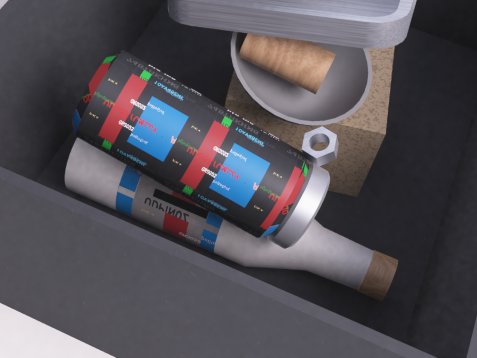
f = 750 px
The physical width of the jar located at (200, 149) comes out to 0.06 metres.
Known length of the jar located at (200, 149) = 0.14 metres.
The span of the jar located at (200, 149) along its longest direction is 0.14 metres.
